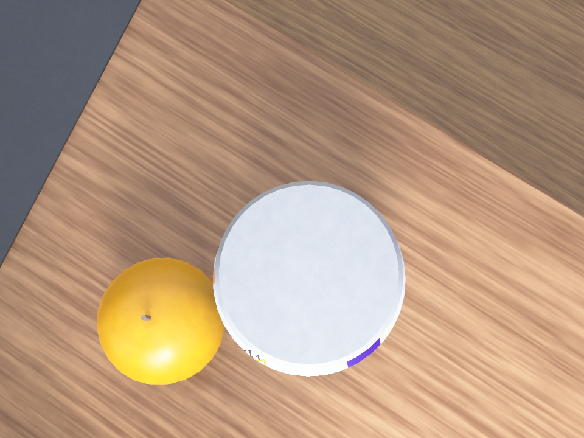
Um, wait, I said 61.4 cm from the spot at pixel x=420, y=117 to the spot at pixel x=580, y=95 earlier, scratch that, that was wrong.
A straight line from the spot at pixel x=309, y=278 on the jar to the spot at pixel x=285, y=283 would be 0.9 cm long.
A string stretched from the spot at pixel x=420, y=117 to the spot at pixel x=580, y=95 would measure 86.3 cm.
